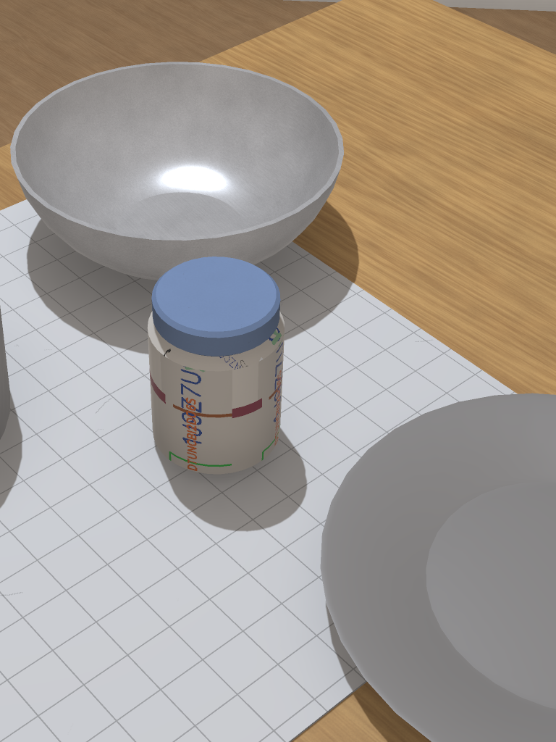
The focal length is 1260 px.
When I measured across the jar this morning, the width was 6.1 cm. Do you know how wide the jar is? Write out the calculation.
True size ≈ 6.1 cm (given)
Answer: 6.1 cm
